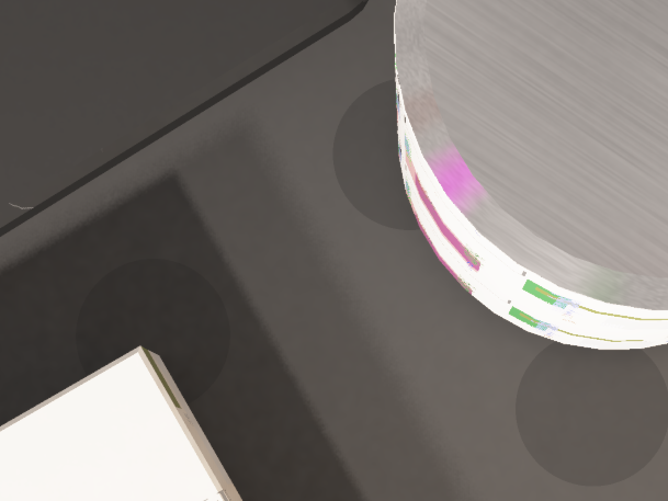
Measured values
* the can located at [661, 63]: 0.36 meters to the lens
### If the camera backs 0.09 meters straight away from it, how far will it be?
Going by the figure you gave, it's 0.45 meters.

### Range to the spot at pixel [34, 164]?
The range from the camera to the spot at pixel [34, 164] is 0.462 meters.

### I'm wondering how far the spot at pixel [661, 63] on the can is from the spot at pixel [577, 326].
Going straight from the spot at pixel [661, 63] on the can to the spot at pixel [577, 326] covers 0.067 meters.

